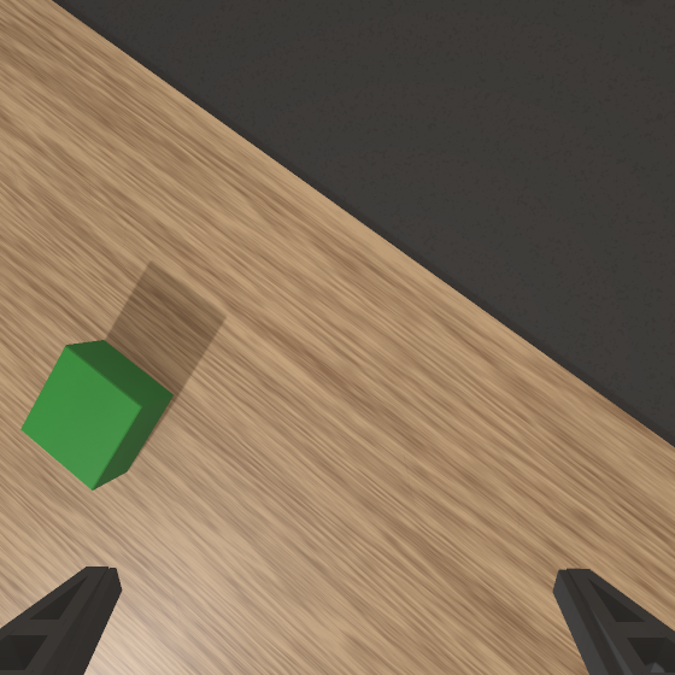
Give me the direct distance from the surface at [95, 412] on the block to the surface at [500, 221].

15.6 cm

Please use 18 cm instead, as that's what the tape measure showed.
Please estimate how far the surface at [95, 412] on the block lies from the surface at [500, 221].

18 cm

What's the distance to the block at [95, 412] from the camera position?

20.3 cm

